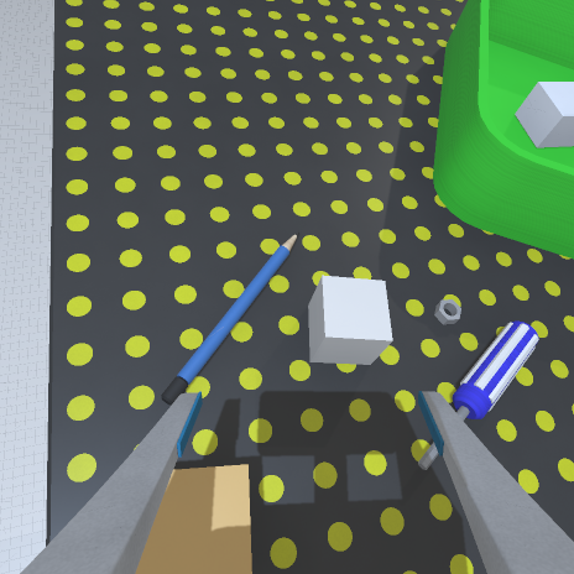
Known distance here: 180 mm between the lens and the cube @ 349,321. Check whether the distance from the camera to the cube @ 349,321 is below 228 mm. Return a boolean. True
